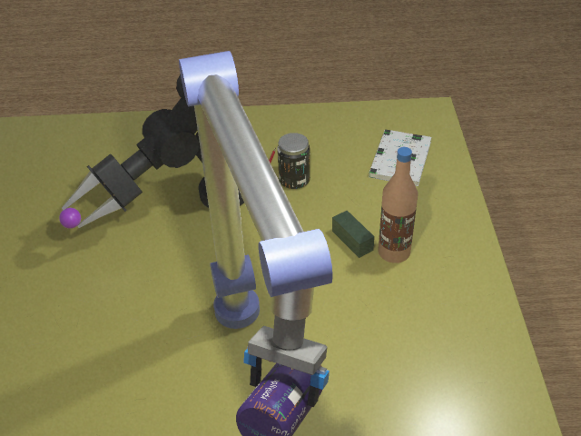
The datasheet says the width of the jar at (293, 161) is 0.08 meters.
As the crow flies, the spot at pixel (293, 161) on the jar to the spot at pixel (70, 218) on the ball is 0.55 meters.
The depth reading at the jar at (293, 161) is 1.83 meters.
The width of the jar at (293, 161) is 0.08 meters.
